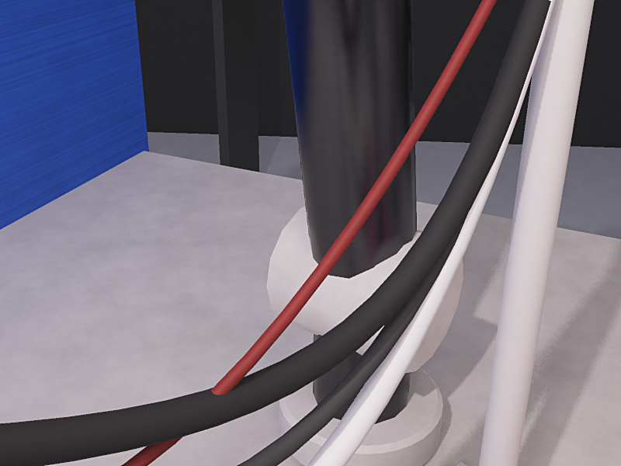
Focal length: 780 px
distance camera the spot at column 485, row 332 73 cm
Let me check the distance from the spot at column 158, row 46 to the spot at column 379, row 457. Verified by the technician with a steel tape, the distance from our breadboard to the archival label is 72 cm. 305 cm
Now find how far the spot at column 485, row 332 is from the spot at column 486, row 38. 271 cm
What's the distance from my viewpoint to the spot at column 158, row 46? 336 cm
